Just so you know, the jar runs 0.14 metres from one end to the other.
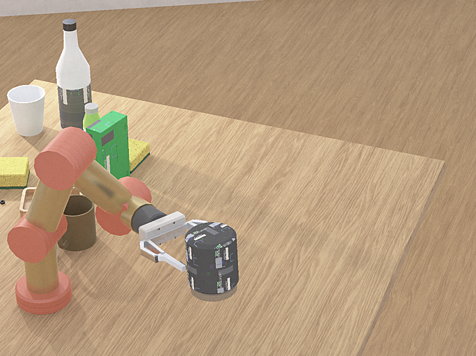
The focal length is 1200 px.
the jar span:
0.14 metres
